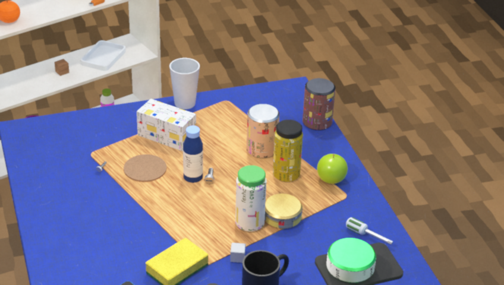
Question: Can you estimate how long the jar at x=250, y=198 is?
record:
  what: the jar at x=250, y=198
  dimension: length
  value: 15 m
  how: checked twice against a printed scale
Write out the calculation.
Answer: 15 m can't be right, so I'll go by the picture.
Distance ≈ 217.1 cm
Opposite edges: (249, 231), (252, 165)
Size in the image = √((252 - 249)² + (231 - 165)²) = 66 px
Focal length ≈ 1020 px
True size = distance × size in the image / focal length = 217.1 × 66 / 1020 = 14.0 cm
